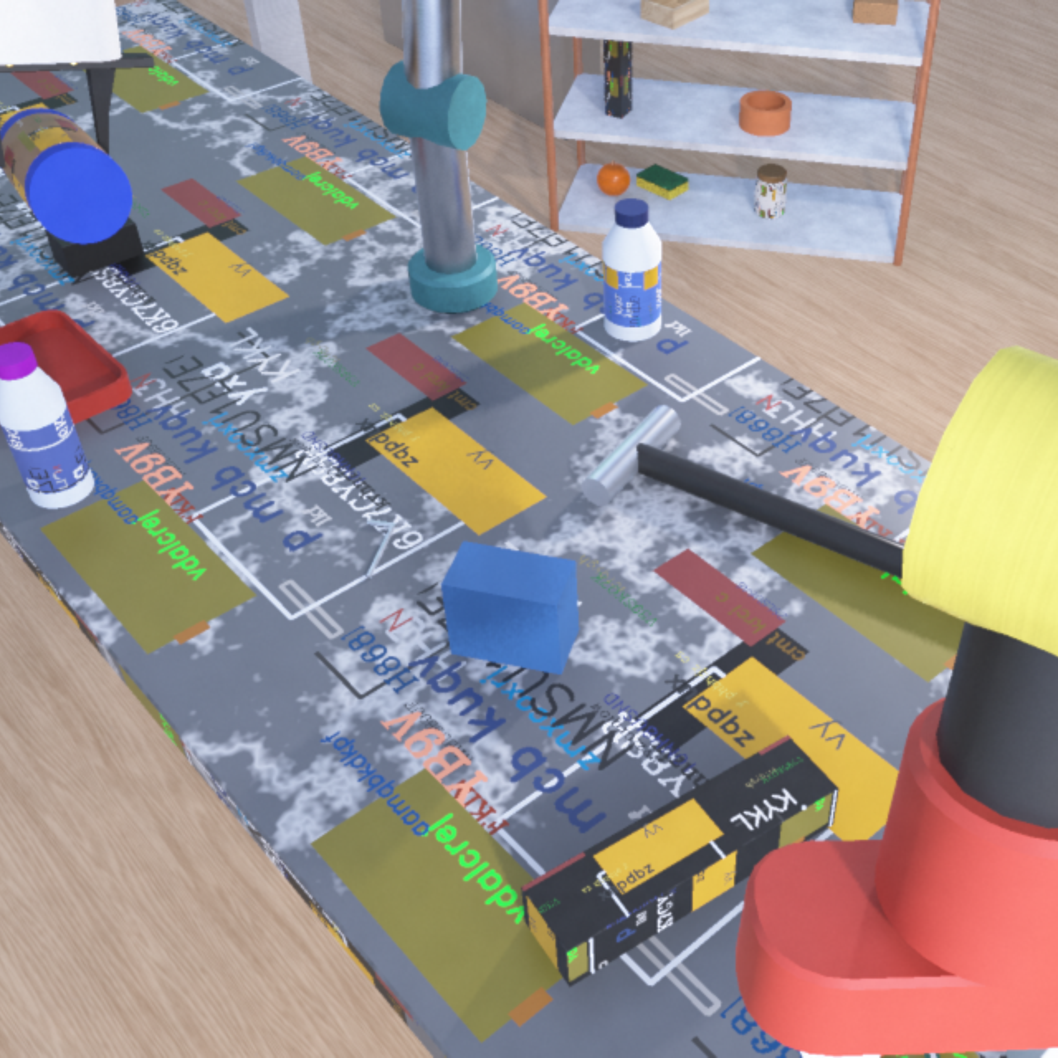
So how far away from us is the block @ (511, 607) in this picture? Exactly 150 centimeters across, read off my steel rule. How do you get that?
150 centimeters can't be right, so I'll go by the picture.
Real size: about 9.4 cm
Endpoints: (443, 595), (578, 619)
Apparent size = sqrt((578 - 443)^2 + (619 - 595)^2) = 137 px
Focal length: about 1350 px
Distance = focal length * real size / apparent size = 1350 * 9.4 / 137 = 92.6 cm
